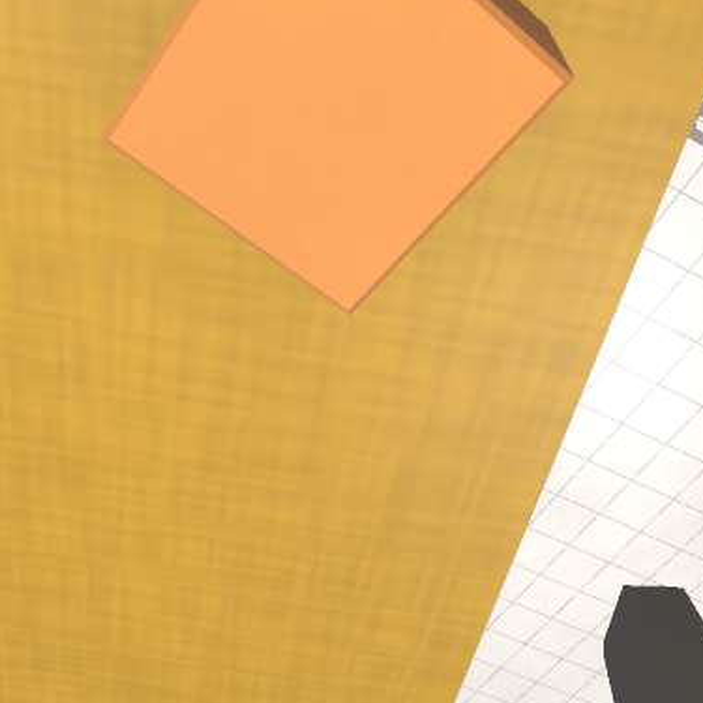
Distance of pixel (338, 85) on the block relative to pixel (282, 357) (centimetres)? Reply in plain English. I get 6.4 centimeters.
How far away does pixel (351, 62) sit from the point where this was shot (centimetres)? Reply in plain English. Close to 11.6 centimeters.
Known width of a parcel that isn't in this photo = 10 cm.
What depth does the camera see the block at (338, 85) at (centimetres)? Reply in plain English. I'd say 11.8 centimeters.
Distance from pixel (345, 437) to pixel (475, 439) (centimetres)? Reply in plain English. Straight line: 2.5 centimeters.
